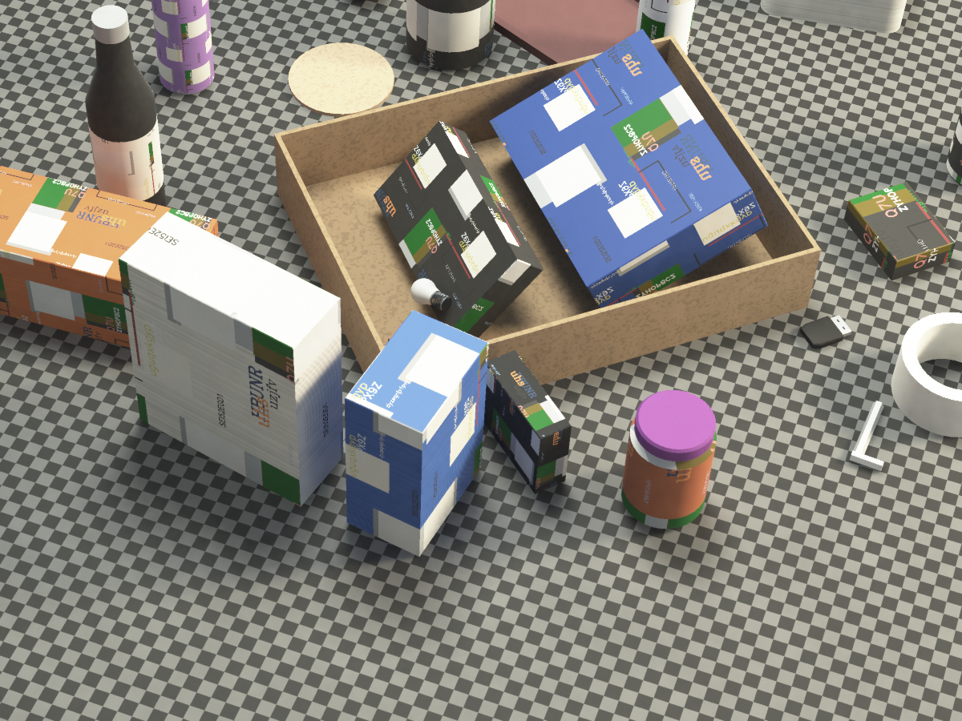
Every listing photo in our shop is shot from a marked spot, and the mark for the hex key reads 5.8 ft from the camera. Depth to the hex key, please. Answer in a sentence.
The camera sees the hex key at a depth of 5.8 ft.
